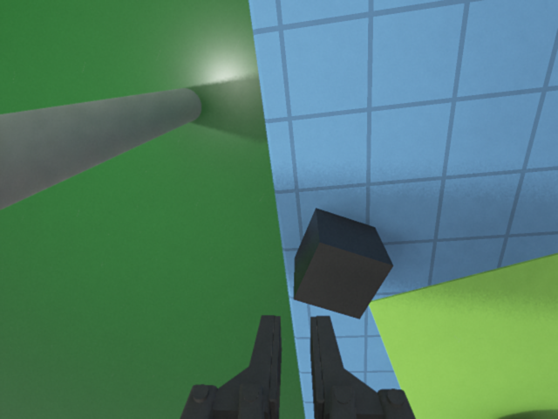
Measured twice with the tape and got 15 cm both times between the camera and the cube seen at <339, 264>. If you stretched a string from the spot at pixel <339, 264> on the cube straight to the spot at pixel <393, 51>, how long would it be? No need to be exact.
11 cm
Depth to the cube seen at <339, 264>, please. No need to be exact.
15 cm
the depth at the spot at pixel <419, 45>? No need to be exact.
14 cm
